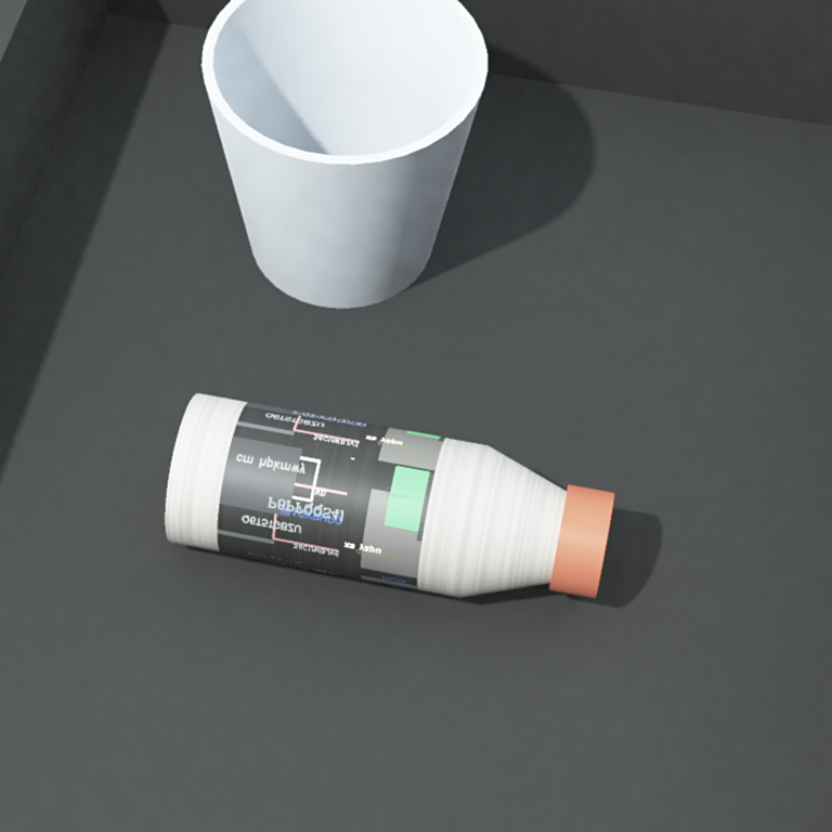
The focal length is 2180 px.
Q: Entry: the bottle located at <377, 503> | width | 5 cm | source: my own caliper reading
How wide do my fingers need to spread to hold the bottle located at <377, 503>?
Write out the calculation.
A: True size ≈ 5.0 cm (given)
There's nothing to calculate: the width is 5.0 cm.
